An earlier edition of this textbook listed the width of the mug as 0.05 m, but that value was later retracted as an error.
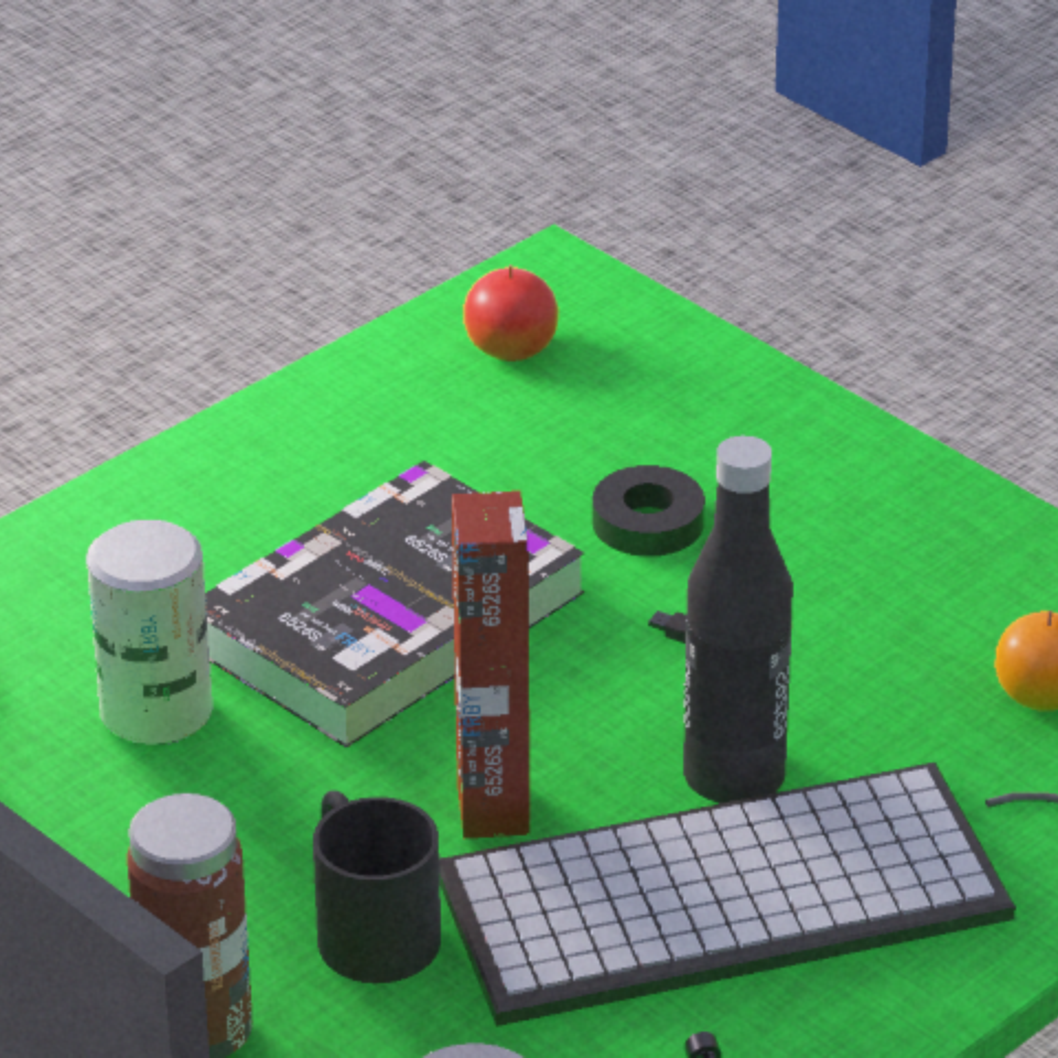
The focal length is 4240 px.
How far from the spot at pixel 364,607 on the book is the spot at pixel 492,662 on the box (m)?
0.21
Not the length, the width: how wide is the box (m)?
0.04
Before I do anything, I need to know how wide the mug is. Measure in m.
0.07
